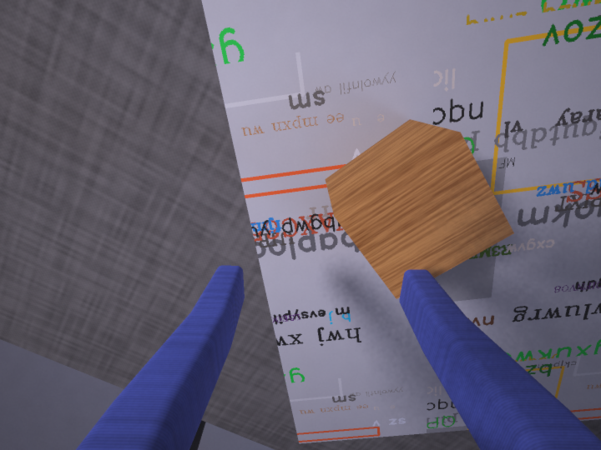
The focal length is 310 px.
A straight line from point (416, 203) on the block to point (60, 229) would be 207 millimetres long.
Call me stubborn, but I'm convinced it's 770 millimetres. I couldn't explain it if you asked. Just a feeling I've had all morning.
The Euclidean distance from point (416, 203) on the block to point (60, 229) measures 207 millimetres.
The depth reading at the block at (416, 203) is 124 millimetres.
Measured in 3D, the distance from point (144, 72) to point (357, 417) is 284 millimetres.
